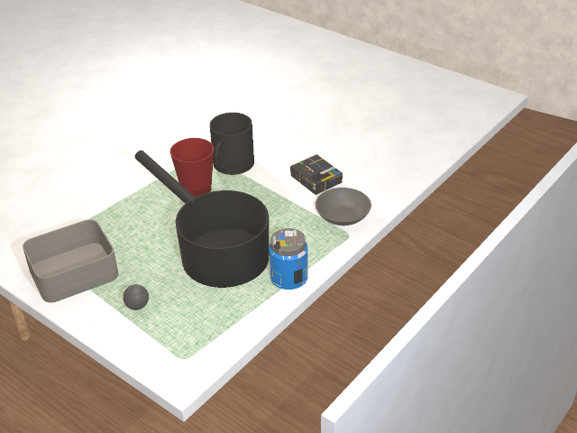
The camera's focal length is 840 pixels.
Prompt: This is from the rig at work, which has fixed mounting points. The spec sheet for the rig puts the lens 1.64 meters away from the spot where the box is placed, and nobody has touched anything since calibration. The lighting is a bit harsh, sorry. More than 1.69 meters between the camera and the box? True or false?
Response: False

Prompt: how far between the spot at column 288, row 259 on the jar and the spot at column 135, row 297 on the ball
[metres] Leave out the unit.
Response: 0.26

